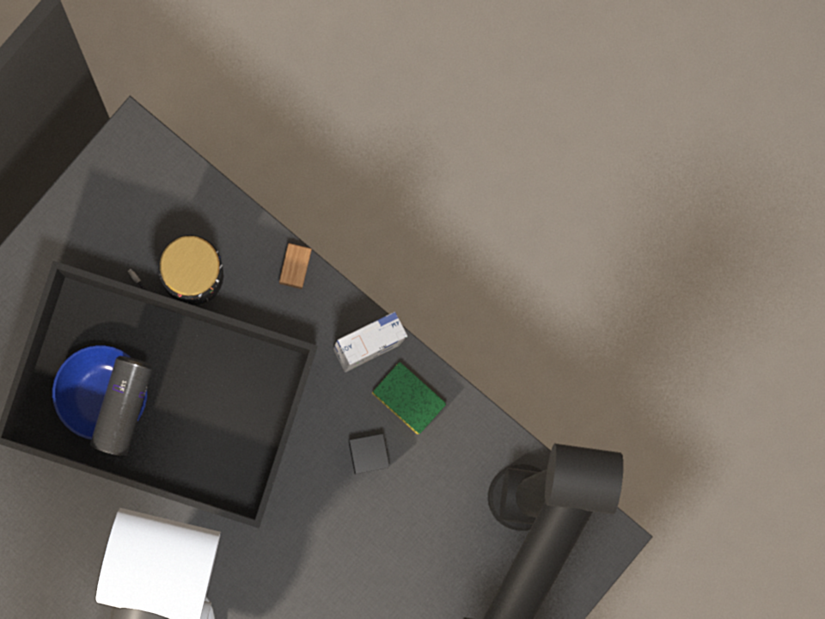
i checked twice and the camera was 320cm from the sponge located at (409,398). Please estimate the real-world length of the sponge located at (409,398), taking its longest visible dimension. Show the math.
Distance ≈ 320.0 cm (your figure)
Opposite edges: (386, 377), (432, 419)
Apparent span = √((432 - 386)² + (419 - 377)²) = 62 px
Focal length ≈ 2130 px
Actual span = distance · apparent span / focal length = 320.0 · 62 / 2130 = 9.3 cm
